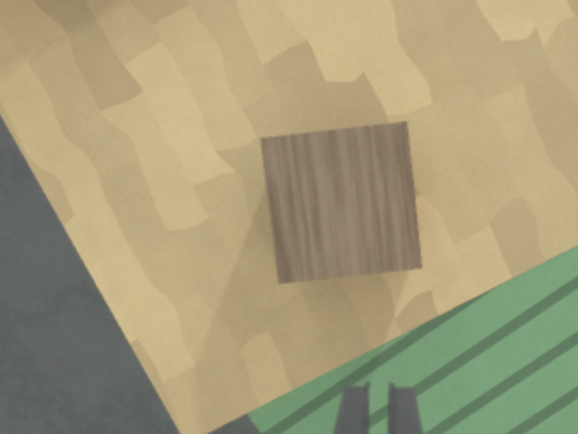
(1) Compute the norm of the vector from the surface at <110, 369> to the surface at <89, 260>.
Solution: 27.4 in.
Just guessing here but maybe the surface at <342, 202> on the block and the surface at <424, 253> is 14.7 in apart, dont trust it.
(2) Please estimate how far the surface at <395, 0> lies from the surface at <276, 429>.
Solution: 6 in.
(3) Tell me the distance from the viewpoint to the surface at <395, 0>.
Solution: 9.1 in.
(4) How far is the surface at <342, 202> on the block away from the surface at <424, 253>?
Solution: 2 in.
